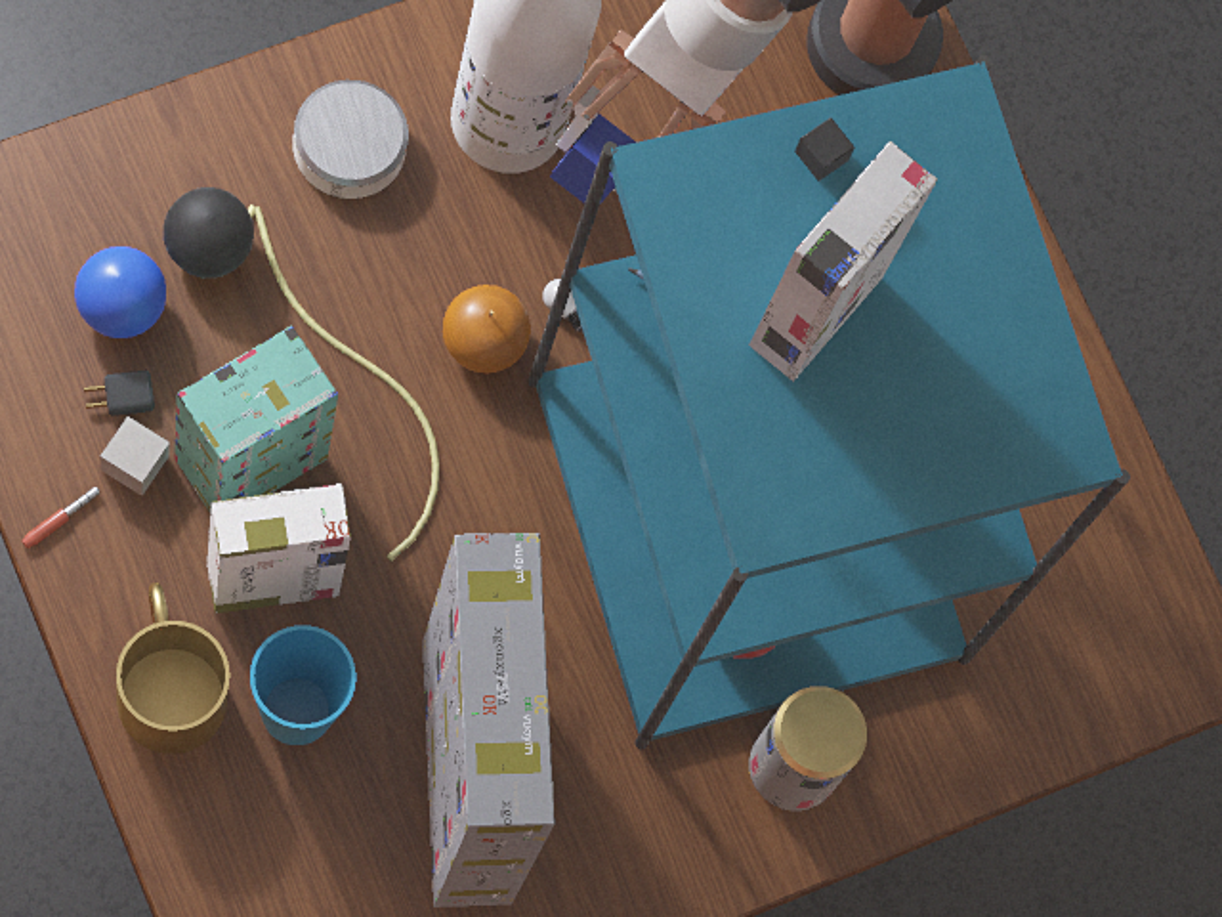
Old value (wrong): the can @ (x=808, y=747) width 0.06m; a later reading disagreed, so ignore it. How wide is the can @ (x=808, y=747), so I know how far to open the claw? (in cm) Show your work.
Depth ≈ 269.3 cm
Opposite edges: (772, 719), (842, 778)
Size in pixels = √((842 - 772)² + (778 - 719)²) = 92 px
Focal length ≈ 3860 px
Physical size = depth × size in pixels / focal length = 269.3 × 92 / 3860 = 6.4 cm
